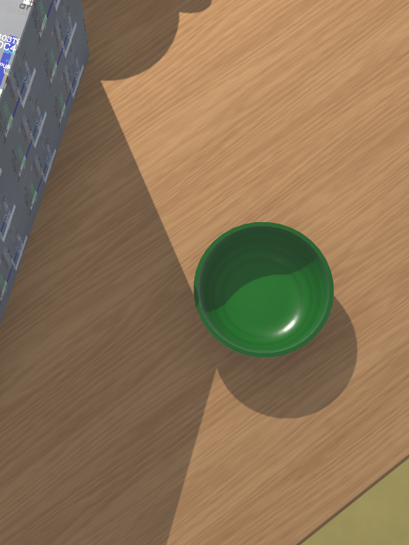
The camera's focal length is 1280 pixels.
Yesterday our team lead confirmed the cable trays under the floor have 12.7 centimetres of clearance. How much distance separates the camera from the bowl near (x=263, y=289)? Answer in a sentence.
It's roughly 87.5 centimetres from the lens.
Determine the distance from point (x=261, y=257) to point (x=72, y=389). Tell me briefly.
15.6 centimetres
